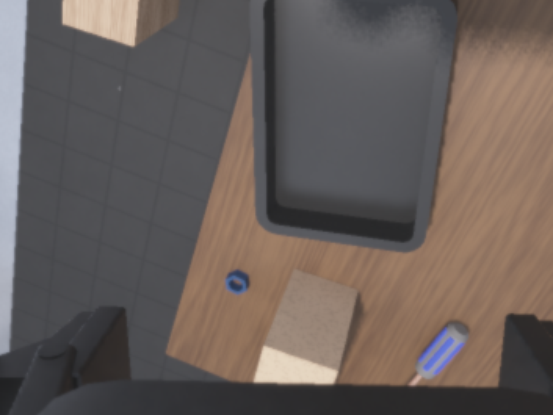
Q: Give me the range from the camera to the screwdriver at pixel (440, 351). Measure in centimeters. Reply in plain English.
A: The screwdriver at pixel (440, 351) sits about 44.6 centimeters away.
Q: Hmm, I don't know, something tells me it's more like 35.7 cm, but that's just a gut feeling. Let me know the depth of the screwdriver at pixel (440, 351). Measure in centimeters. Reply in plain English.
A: Around 44.6 centimeters.
